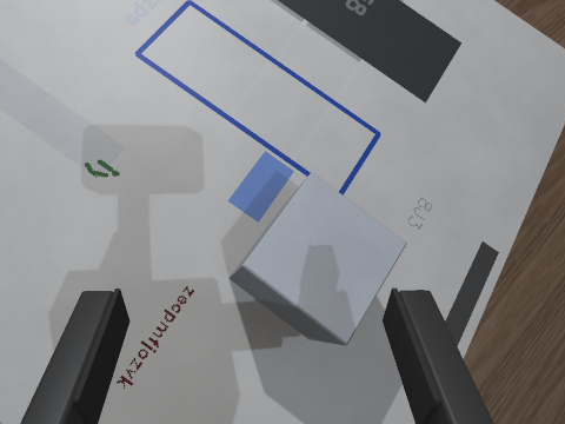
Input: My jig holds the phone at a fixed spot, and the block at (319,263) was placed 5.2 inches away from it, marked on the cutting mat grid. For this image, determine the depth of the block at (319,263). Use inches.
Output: 5.2
